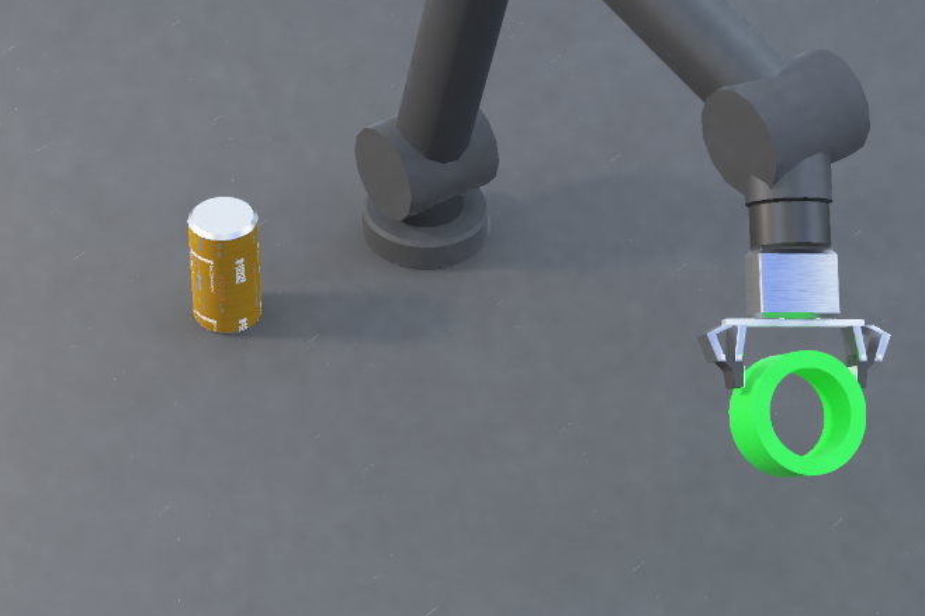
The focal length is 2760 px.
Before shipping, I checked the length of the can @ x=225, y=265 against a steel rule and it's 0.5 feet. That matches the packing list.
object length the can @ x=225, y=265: 0.5 feet
